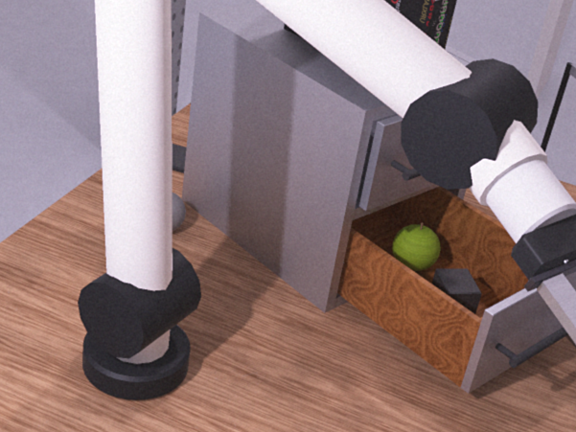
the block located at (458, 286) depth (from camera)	125.8 cm.
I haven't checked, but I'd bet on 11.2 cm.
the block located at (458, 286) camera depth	125.8 cm.
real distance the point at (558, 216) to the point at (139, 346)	46.3 cm.
